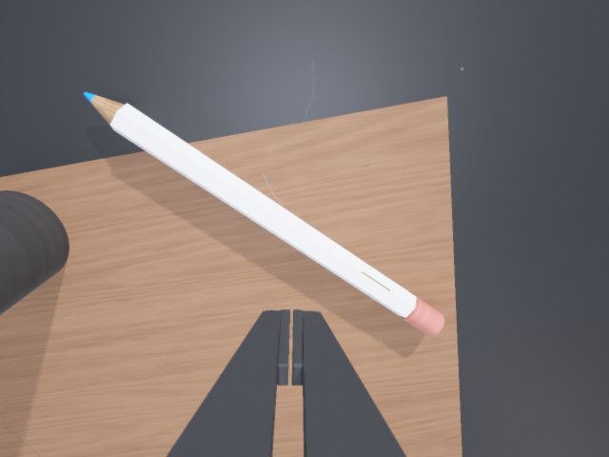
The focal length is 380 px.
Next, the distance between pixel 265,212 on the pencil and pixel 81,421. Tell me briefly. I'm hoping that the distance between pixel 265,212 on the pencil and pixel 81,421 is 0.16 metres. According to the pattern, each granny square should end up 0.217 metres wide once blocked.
Roughly 0.138 metres.
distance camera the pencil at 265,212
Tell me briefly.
It's 0.127 metres away.
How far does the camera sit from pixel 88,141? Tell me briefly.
0.13 metres from the camera.
